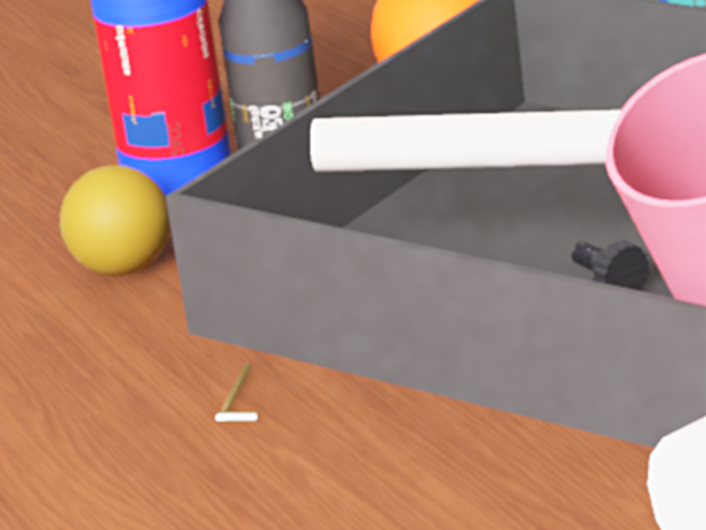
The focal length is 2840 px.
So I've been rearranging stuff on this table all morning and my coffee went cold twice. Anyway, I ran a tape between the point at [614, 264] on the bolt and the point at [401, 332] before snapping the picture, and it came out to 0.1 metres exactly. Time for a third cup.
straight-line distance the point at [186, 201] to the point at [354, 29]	0.3 metres
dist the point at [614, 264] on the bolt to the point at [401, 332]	0.1 metres
